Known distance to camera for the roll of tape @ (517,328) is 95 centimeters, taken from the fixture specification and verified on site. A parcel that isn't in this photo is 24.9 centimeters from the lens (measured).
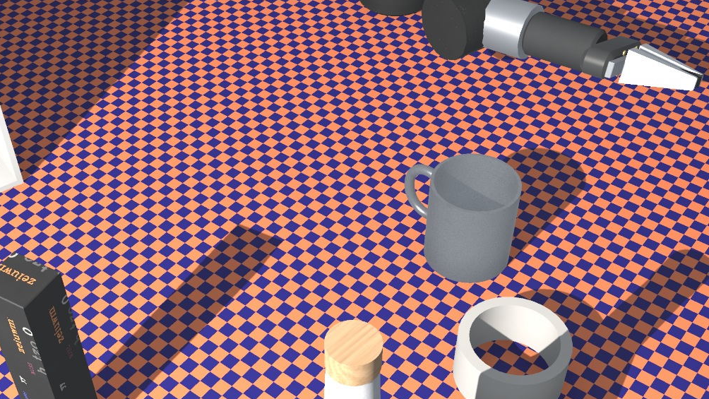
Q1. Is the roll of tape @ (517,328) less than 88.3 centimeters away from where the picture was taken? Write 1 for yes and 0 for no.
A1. 0

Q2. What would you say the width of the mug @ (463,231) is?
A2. 9.9 centimeters

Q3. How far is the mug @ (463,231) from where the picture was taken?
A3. 97.2 centimeters

